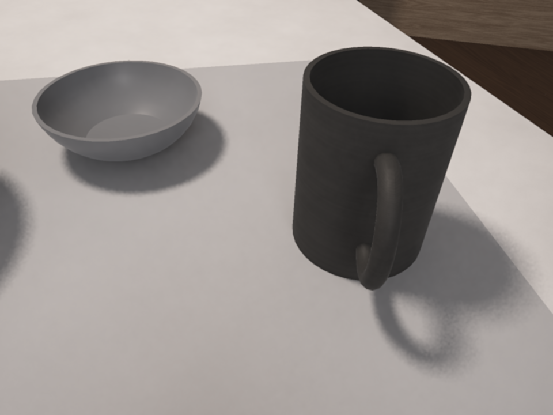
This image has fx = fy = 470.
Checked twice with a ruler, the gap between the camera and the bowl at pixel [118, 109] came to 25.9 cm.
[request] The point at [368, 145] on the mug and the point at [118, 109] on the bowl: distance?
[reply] 16.8 cm
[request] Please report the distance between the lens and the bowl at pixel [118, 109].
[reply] 25.9 cm
